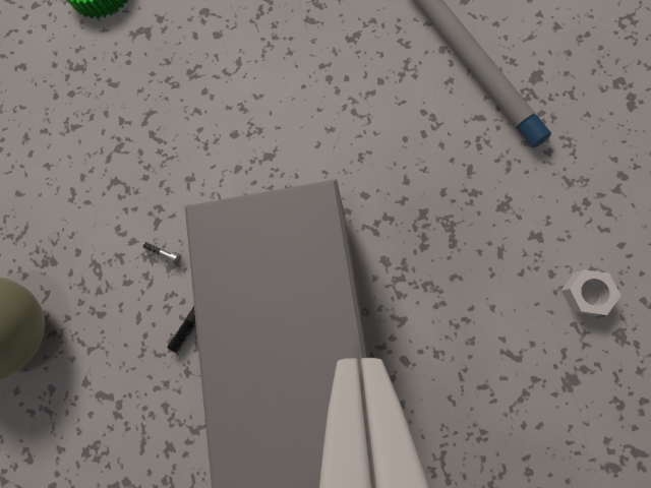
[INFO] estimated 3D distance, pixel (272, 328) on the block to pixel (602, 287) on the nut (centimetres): 12.9
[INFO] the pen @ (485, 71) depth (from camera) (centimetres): 19.6
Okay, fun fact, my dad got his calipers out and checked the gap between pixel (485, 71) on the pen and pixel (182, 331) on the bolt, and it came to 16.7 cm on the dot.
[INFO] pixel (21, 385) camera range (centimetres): 19.8
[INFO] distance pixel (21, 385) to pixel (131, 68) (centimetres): 15.2
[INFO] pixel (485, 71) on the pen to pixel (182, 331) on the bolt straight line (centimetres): 16.7
